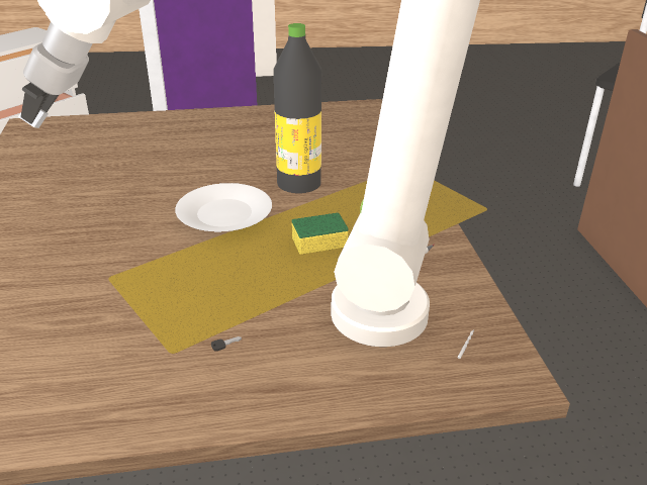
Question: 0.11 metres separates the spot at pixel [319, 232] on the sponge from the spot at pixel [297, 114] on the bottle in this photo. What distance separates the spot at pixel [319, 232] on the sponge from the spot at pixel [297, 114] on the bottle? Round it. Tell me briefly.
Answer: From what you told me, 0.11 metres.

